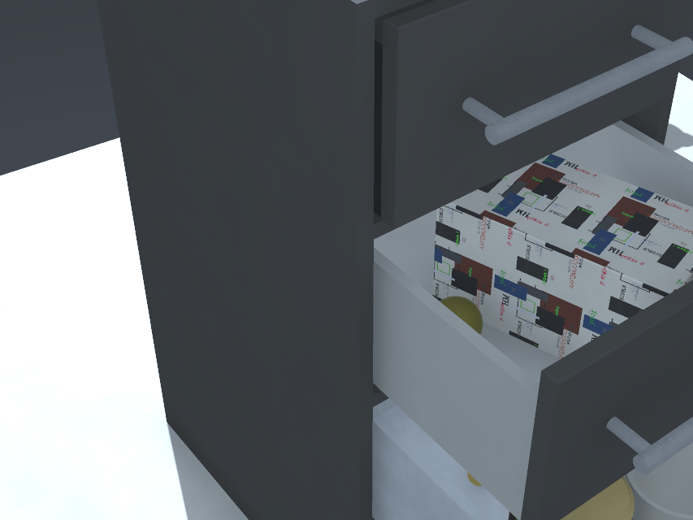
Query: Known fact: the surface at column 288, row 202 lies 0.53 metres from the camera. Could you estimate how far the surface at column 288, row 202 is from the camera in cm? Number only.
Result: 53
